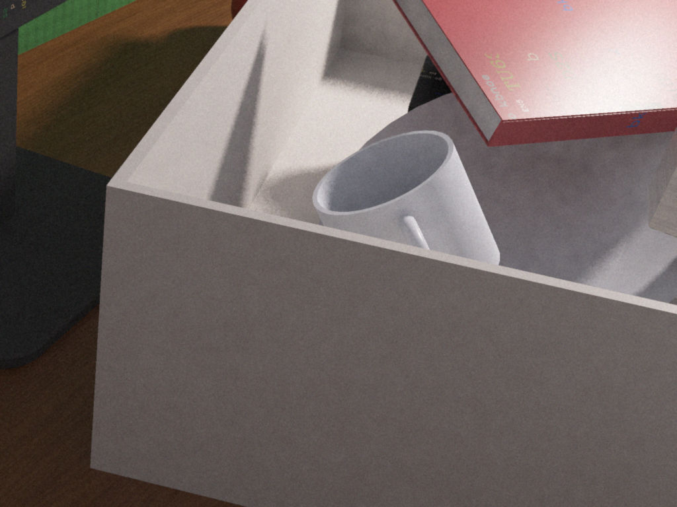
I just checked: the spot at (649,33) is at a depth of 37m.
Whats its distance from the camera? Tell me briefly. That 37m doesn't fit this picture. I'd estimate 0.98m.
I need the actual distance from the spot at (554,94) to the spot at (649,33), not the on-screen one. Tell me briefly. approx 0.126m
